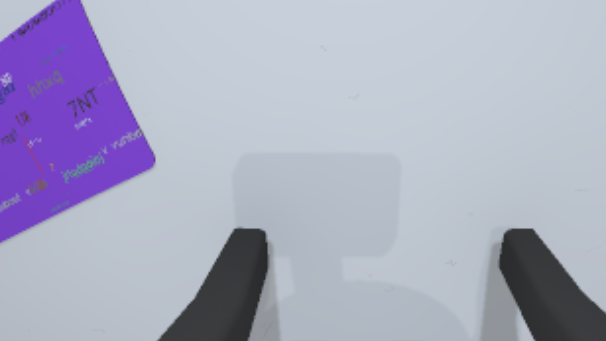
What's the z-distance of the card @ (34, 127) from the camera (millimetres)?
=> 125
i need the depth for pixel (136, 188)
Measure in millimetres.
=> 130
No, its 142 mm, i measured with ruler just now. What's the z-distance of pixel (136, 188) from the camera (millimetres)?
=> 142
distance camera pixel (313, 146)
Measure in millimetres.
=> 133
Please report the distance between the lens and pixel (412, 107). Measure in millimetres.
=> 127
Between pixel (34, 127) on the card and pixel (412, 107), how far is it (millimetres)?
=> 119
